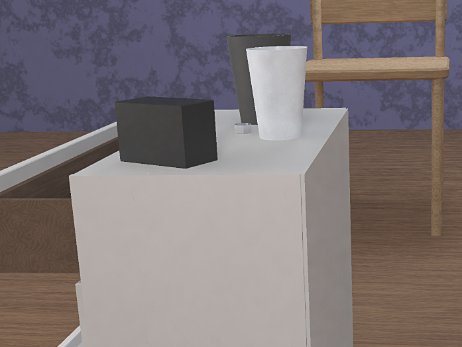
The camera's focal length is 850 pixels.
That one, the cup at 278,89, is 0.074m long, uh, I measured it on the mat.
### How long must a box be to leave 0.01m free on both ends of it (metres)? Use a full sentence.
Going by the figure you gave, it's 0.094m.

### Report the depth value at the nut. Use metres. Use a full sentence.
The camera is separated from the nut by 0.718m.

